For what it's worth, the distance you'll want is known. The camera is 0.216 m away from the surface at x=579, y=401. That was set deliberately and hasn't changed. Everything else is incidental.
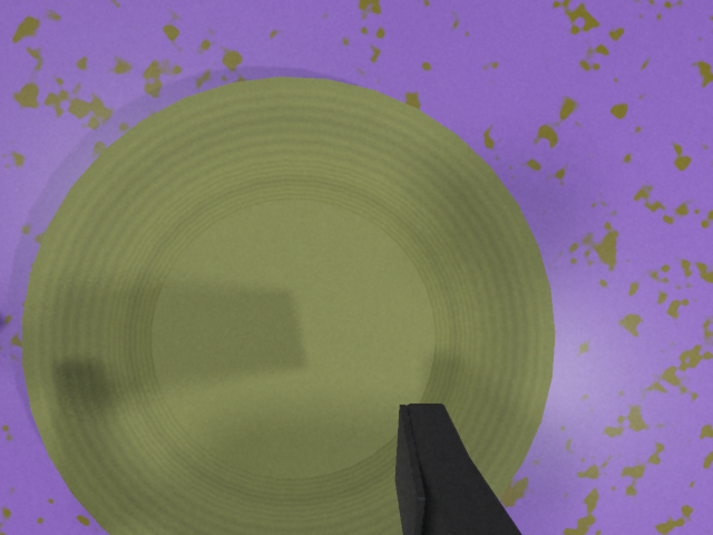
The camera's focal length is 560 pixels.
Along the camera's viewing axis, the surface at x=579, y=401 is 0.216 m out.
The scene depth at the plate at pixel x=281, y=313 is 0.198 m.
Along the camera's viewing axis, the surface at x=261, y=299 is 0.197 m out.
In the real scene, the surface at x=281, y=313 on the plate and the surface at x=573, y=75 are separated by 0.135 m, point to point.
